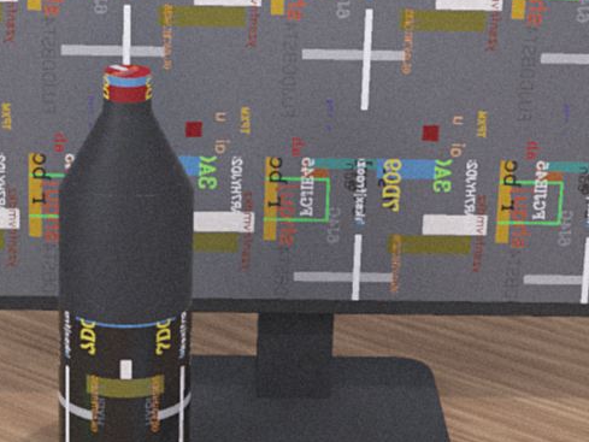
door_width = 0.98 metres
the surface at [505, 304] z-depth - 1.73 metres
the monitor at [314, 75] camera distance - 1.66 metres
